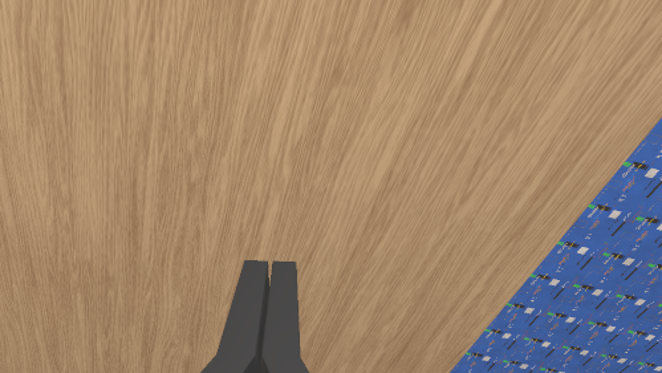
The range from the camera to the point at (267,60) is 38.1 cm.
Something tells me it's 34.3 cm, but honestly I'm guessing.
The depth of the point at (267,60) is 38.1 cm.
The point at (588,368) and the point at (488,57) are 199.4 cm apart.
